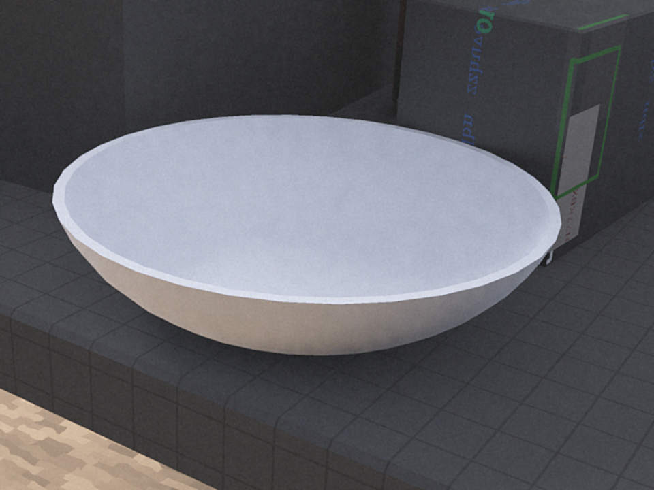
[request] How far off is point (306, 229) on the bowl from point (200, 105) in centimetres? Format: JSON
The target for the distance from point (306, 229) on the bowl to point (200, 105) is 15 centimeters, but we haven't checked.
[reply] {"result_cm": 7.2}
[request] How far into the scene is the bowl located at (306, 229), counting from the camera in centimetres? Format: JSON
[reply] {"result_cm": 34.1}
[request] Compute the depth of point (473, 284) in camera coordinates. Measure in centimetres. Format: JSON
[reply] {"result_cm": 24.2}
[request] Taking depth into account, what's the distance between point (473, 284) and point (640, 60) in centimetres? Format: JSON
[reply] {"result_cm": 14.4}
